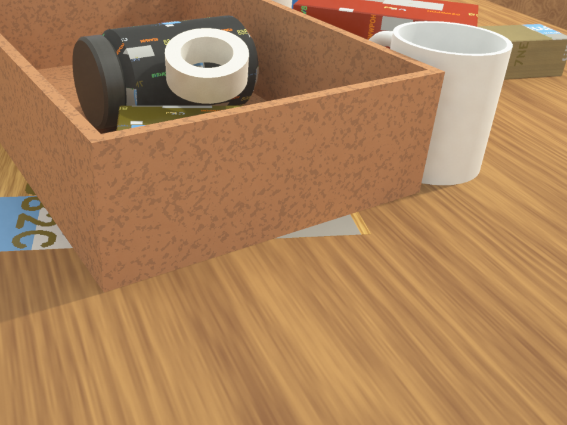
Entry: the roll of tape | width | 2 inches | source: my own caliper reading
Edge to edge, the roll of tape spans 2 inches.
